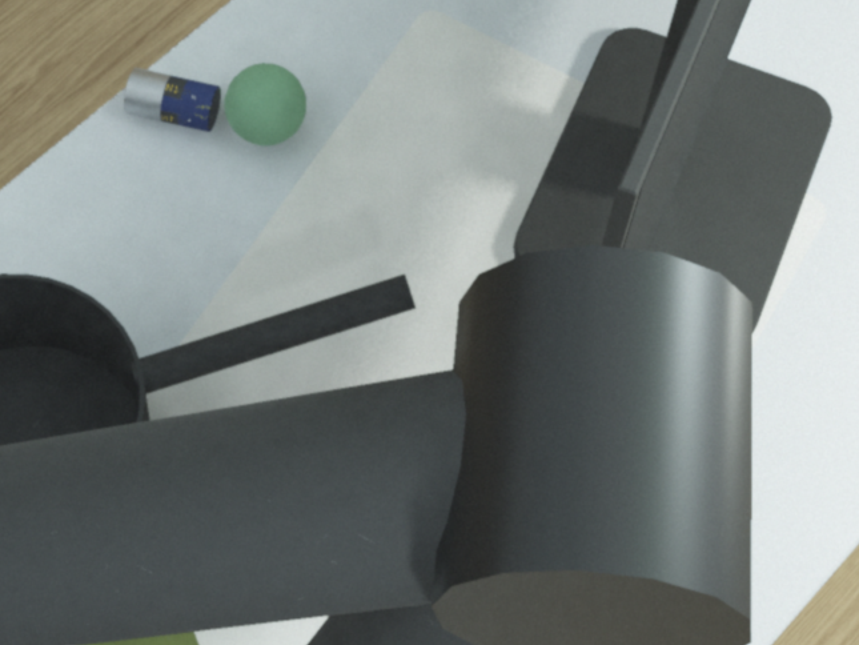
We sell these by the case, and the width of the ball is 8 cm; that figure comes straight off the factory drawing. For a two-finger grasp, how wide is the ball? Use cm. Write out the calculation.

True size = 8.0 cm (from the question)
There's nothing to calculate: the width is 8.0 cm.
